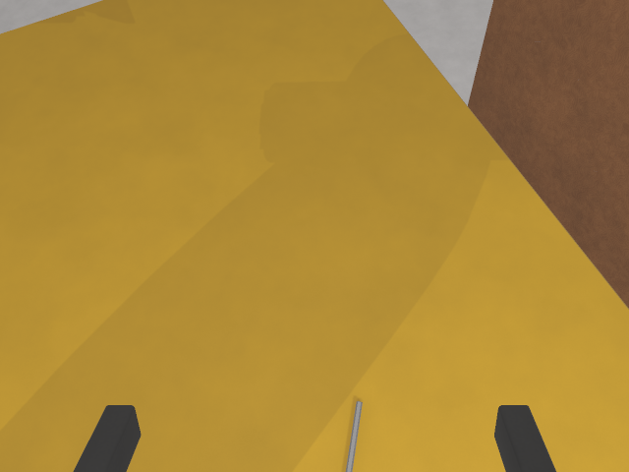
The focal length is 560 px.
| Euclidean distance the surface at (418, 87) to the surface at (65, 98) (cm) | 34 |
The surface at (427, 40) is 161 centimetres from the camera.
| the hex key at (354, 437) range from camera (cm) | 40 |
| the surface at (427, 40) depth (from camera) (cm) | 161 |
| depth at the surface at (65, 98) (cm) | 59 |
